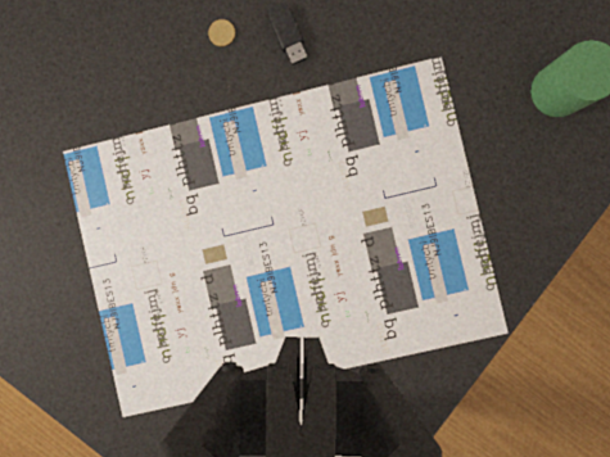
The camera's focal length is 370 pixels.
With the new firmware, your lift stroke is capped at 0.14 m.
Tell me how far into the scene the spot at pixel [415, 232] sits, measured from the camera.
0.274 m
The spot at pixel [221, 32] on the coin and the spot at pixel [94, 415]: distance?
0.309 m
